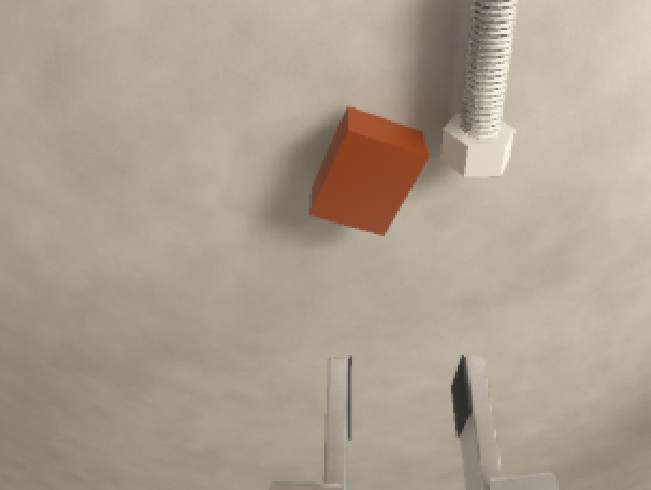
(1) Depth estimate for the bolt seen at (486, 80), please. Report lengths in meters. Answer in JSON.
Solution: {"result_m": 0.168}
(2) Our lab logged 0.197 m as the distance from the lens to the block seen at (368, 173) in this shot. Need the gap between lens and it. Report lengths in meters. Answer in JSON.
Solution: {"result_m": 0.197}
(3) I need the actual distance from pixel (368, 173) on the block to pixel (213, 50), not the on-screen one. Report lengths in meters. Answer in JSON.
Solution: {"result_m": 0.076}
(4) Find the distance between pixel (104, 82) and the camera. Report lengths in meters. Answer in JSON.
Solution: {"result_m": 0.192}
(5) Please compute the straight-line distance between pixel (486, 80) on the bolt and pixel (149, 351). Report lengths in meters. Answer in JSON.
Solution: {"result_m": 0.261}
